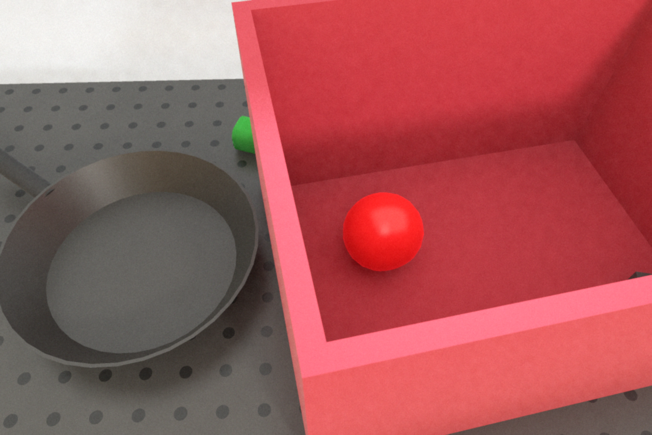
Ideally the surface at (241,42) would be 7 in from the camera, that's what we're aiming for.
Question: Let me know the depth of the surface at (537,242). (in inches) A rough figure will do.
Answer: 20

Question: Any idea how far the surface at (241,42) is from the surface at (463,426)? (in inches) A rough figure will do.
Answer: 13

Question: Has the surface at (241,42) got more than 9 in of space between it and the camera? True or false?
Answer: true

